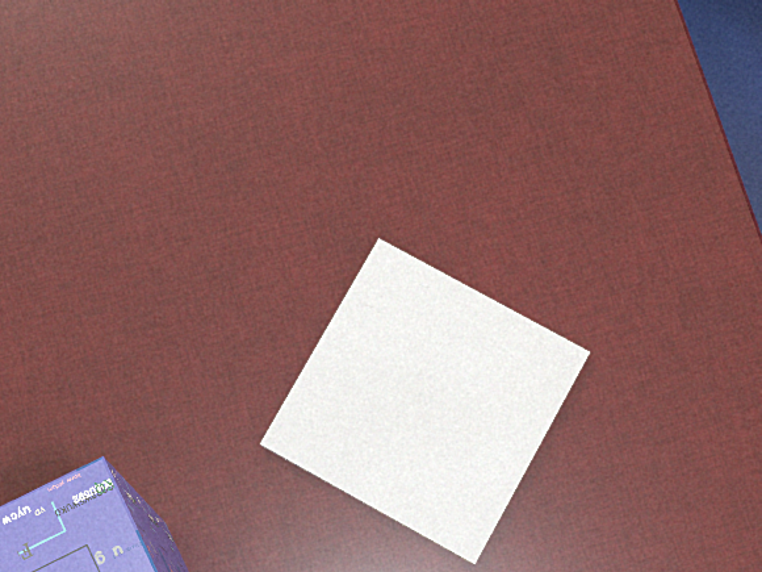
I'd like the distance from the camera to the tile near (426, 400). about 69 cm
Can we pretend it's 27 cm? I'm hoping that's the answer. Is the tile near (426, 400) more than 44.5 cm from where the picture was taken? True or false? true
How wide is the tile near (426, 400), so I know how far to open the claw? about 9.3 cm
